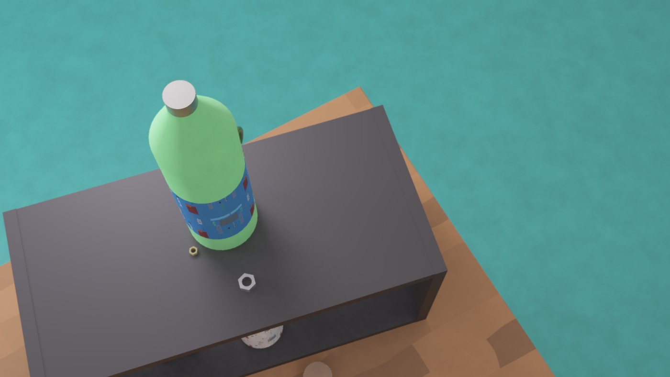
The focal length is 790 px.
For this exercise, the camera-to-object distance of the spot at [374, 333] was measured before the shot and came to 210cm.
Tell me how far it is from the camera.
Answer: 210cm
